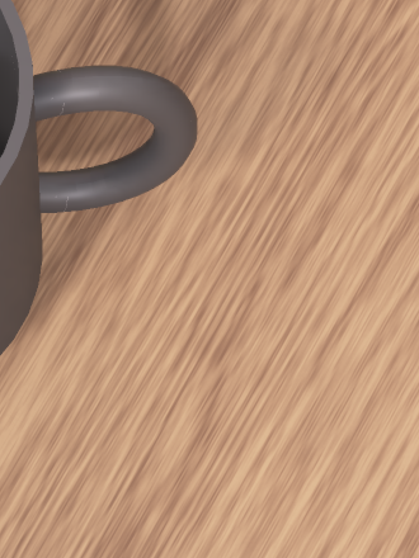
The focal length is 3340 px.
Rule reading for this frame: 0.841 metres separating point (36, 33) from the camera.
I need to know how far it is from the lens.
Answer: 0.841 metres
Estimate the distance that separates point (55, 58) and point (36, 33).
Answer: 0.009 metres
